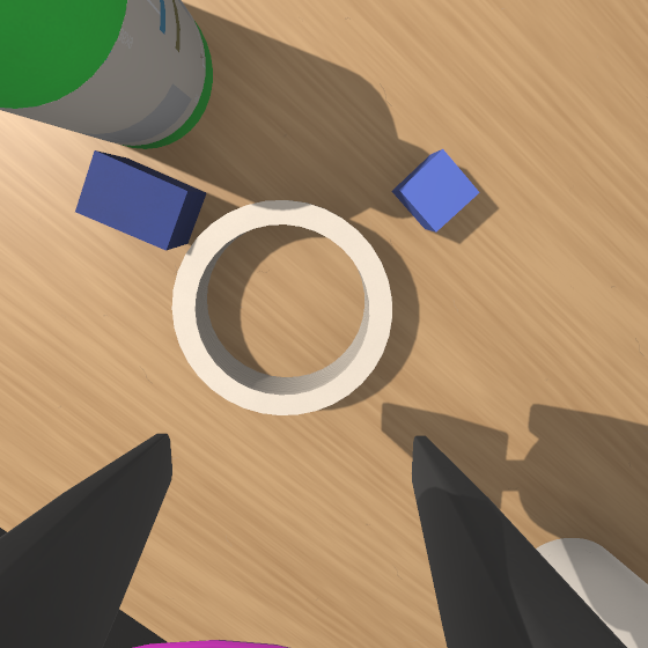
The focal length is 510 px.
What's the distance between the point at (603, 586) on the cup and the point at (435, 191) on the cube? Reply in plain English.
The direct distance between the point at (603, 586) on the cup and the point at (435, 191) on the cube works out to 7.7 in.
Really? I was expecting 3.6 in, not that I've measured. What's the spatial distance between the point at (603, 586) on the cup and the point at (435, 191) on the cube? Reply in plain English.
The point at (603, 586) on the cup and the point at (435, 191) on the cube are 7.7 in apart.
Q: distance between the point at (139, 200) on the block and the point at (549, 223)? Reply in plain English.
The distance from the point at (139, 200) on the block to the point at (549, 223) is 7.1 in.
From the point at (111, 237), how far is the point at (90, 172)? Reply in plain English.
Measured in 3D, the distance from the point at (111, 237) to the point at (90, 172) is 1.8 in.
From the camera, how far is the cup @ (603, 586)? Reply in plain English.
The cup @ (603, 586) is at a depth of 9.2 in.
